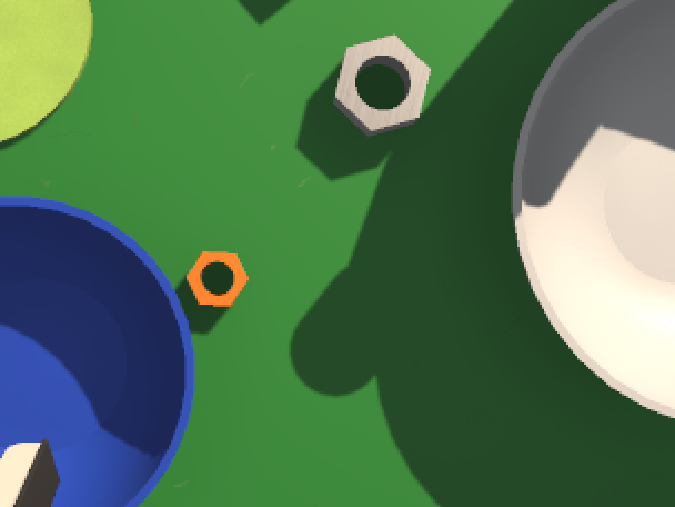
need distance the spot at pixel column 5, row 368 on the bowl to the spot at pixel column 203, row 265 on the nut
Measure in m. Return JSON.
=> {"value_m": 0.079}
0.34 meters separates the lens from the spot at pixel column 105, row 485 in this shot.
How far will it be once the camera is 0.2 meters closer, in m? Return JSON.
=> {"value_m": 0.14}
